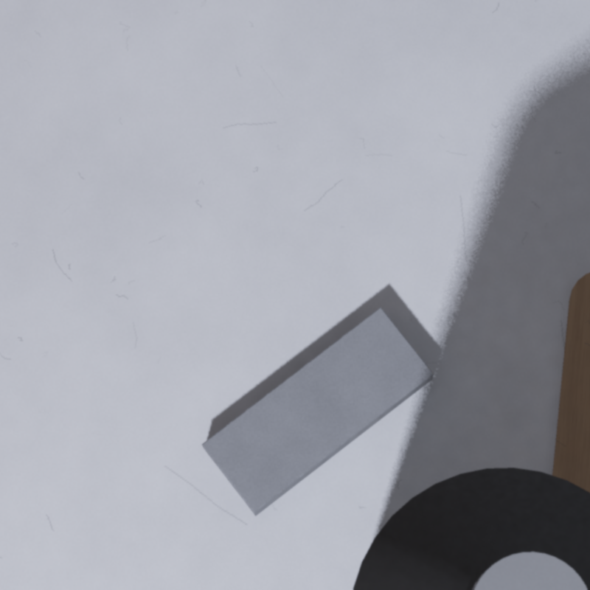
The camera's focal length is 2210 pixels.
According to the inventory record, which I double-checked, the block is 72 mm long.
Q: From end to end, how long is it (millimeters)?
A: 72
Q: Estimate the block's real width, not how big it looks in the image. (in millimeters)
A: 28
